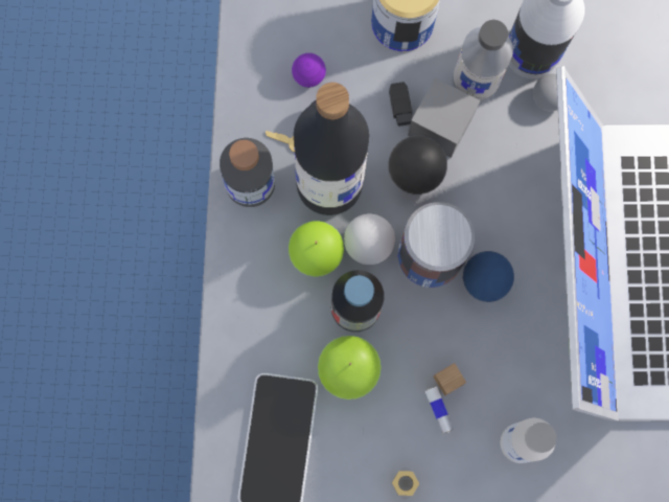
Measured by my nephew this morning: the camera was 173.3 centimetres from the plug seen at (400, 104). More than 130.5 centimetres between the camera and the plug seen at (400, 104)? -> Yes
